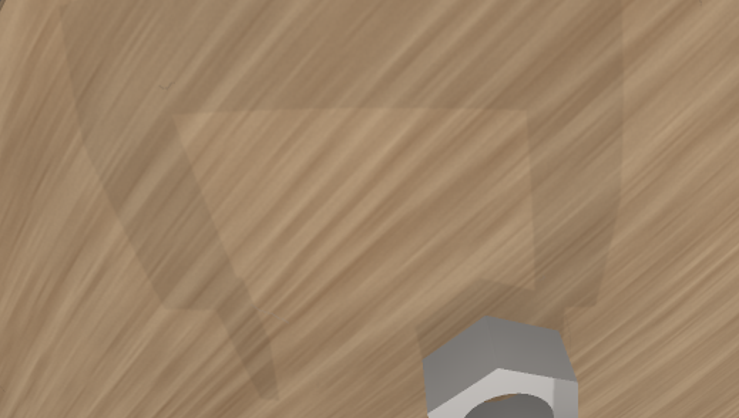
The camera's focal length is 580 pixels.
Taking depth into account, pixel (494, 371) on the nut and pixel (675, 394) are 2.7 inches apart.
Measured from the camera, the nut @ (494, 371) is 4.3 inches away.
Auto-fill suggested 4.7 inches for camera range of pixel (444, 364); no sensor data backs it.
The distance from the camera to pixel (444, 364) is 4.8 inches.
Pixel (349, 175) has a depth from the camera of 4.2 inches.
